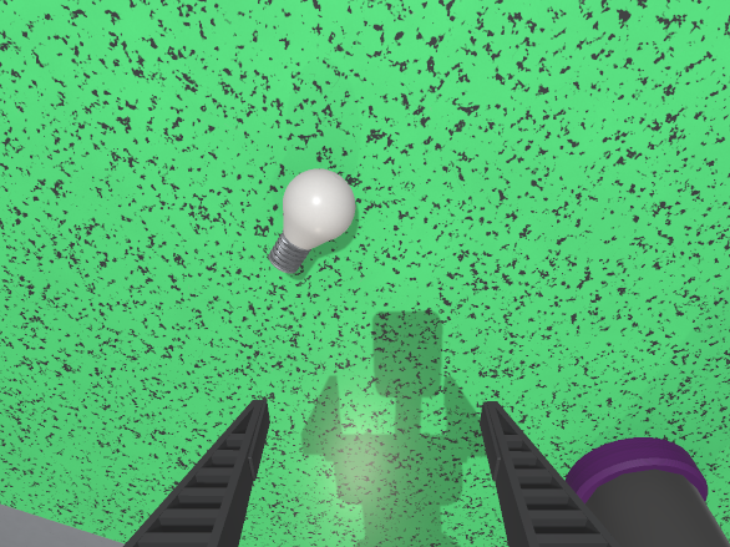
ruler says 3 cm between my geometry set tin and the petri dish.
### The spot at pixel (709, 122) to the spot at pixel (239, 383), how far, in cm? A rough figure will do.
29 cm

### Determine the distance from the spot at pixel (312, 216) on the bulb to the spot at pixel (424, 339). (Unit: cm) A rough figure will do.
11 cm

